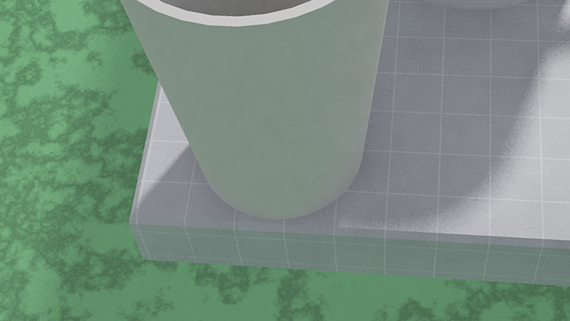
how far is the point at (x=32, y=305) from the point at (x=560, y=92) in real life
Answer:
92.4 cm
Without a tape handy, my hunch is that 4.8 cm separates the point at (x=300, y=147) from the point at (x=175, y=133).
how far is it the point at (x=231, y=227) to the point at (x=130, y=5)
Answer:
10.9 cm
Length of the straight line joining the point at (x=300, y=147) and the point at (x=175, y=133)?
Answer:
7.8 cm
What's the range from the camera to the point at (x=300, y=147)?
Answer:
31.3 cm
